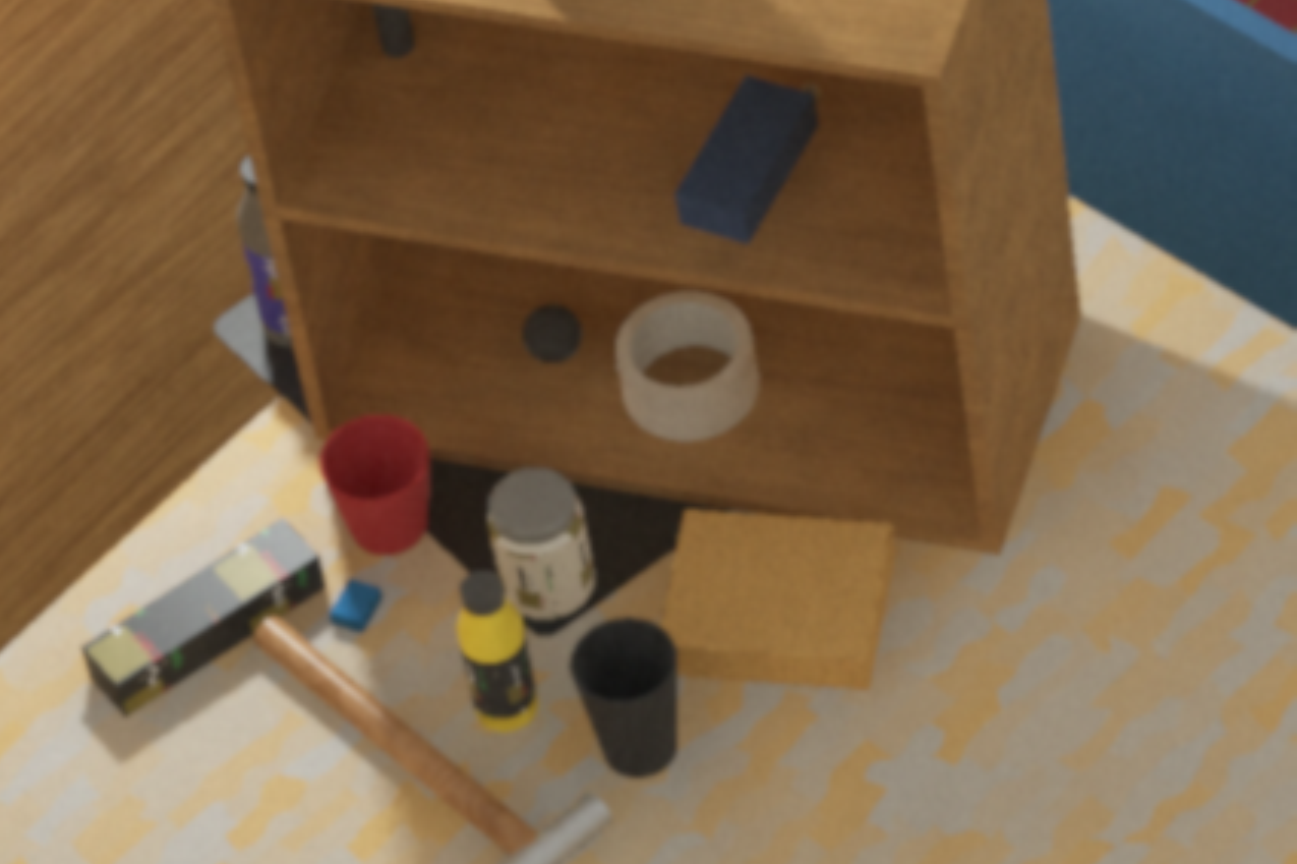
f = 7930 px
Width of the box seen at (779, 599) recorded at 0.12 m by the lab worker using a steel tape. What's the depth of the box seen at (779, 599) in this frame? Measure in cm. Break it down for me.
True size ≈ 12.0 cm (as stated)
Endpoints: (671, 591), (884, 607)
Size in pixels = √((884 − 671)² + (607 − 591)²) = 214 px
Depth = focal length × true size ÷ size in pixels = 7930 × 12.0 ÷ 214 = 444.7 cm
